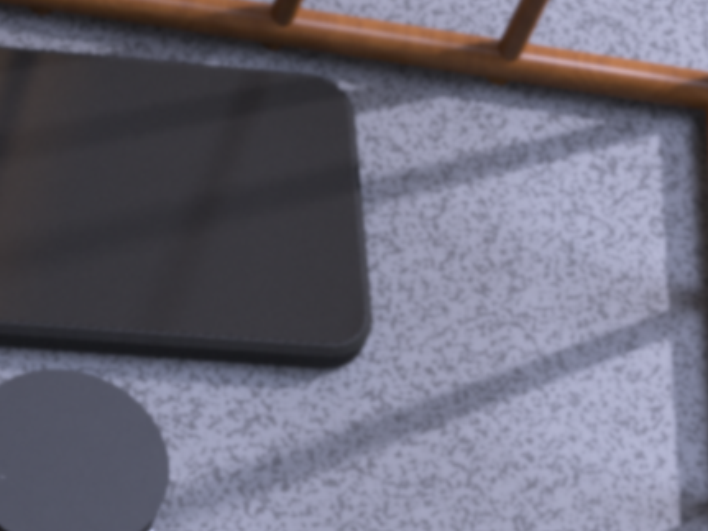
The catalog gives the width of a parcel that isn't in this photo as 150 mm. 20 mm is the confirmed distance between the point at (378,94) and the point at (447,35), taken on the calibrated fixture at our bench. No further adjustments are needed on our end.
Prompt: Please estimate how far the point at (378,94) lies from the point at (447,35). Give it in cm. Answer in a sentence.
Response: Measured in 3D, the distance from the point at (378,94) to the point at (447,35) is 2 cm.

